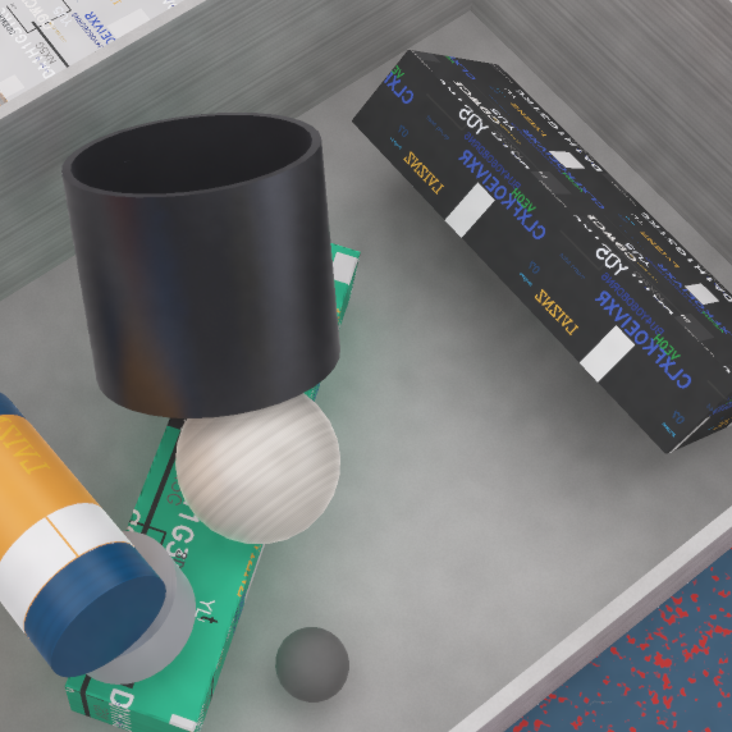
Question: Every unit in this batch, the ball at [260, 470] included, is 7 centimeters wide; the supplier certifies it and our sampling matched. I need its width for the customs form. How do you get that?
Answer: Actual size = 7.0 cm (given)
No estimate is needed, so the answer is 7.0 cm.
